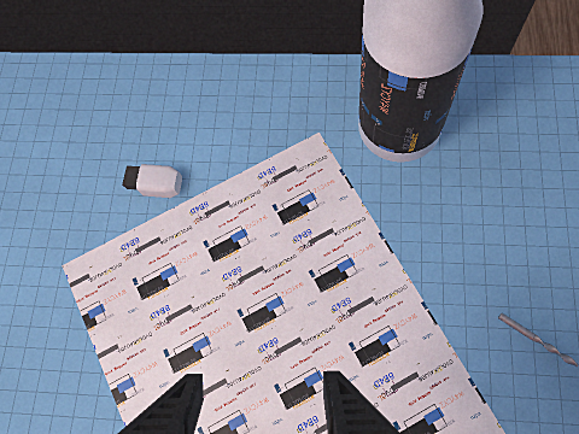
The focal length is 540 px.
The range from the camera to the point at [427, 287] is 36.3 cm.
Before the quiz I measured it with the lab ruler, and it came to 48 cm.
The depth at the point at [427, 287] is 48 cm.
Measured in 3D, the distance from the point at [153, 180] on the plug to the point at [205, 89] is 11.9 cm.
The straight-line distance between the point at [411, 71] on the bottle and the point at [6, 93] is 44.3 cm.
